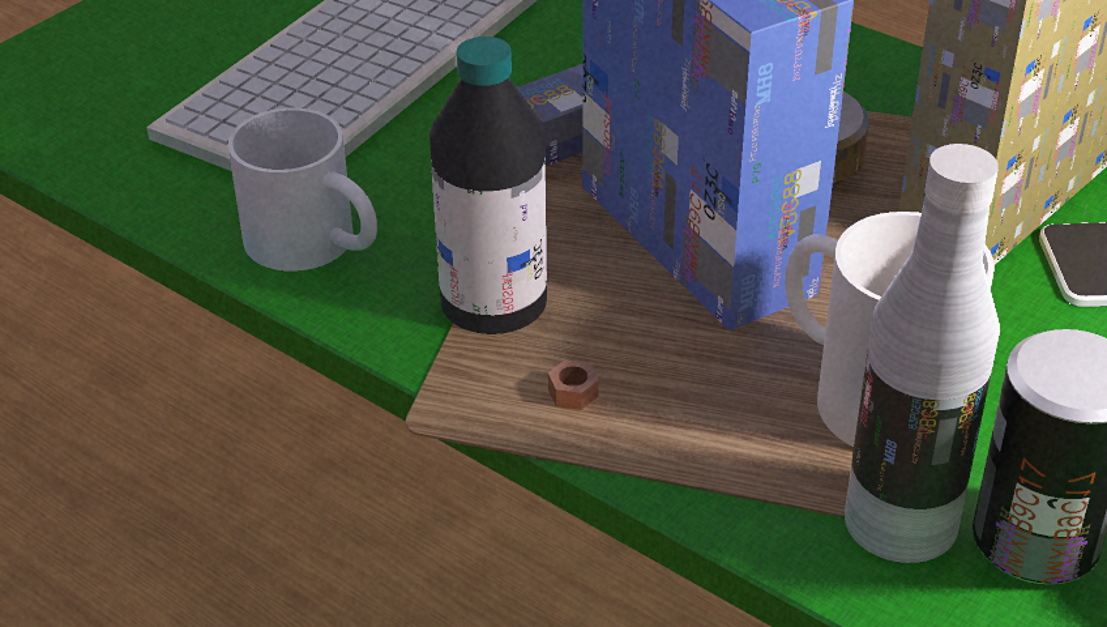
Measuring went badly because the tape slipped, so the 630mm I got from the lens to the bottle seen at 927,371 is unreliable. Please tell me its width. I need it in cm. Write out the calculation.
Distance from the camera ≈ 82.5 cm
Opposite edges: (870, 340), (993, 365)
Apparent size = √((993 − 870)² + (365 − 340)²) = 126 px
Focal length ≈ 1730 px
Actual size = distance from the camera × apparent size / focal length = 82.5 × 126 / 1730 = 6.0 cm
